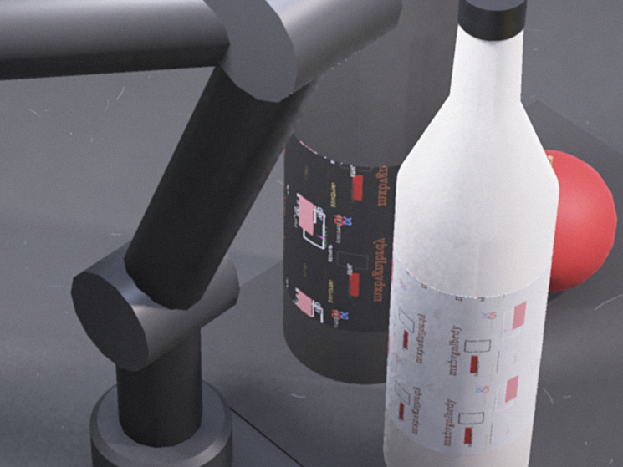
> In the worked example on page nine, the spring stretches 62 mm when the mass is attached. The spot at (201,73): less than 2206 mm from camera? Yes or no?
Yes
